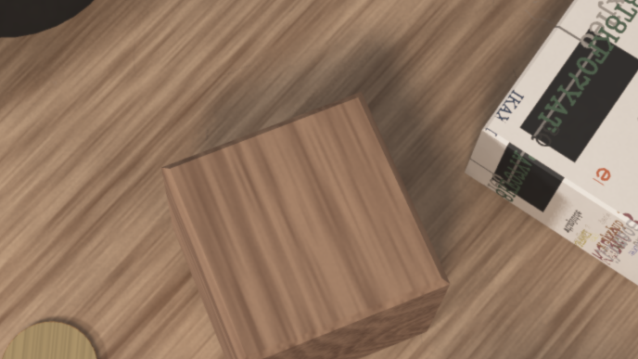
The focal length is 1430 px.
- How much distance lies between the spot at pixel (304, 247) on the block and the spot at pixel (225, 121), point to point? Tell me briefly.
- Looks like 6.7 centimetres.
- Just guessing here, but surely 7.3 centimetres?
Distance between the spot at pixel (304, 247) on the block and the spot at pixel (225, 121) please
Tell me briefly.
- Around 6.7 centimetres.
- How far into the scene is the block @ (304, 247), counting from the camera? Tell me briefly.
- Somewhere near 29.2 centimetres.
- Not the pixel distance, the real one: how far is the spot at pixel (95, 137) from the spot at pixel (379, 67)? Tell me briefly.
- approx 7.2 centimetres
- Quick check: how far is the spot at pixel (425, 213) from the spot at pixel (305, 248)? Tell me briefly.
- Just about 5.9 centimetres.
